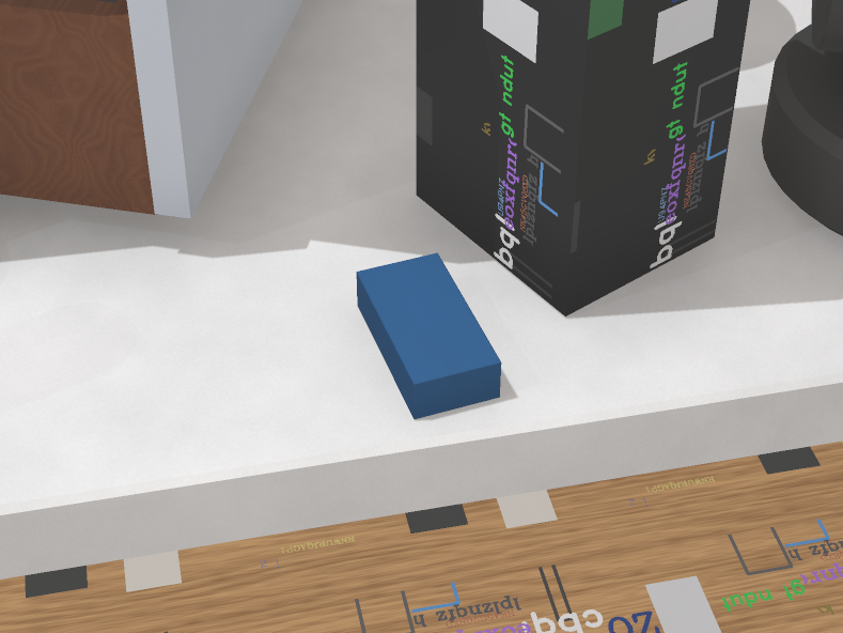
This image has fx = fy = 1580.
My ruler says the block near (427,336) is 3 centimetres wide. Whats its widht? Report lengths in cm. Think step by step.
Real size ~ 3.0 cm (from the question)
So the width is 3.0 cm.
